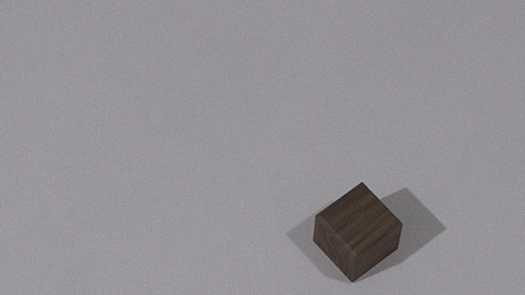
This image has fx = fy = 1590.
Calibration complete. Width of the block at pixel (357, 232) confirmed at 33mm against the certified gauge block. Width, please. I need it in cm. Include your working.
True size = 3.3 cm (given)
There's nothing to calculate: the width is 3.3 cm.
